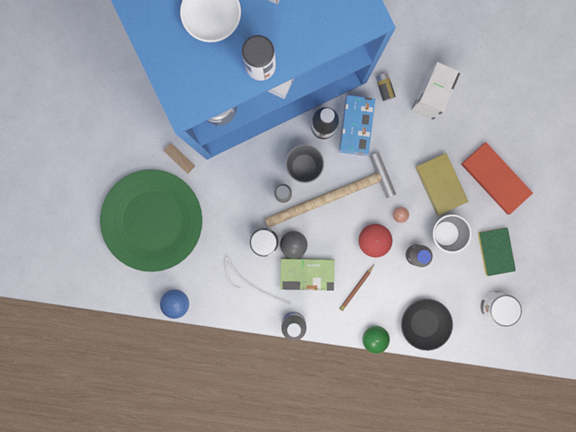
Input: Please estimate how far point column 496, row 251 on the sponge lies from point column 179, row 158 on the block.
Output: 79 cm
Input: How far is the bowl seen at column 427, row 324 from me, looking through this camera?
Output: 217 cm
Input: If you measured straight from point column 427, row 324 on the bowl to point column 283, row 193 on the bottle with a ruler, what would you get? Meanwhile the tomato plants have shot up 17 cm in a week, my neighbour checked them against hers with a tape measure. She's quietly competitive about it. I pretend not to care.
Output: 48 cm
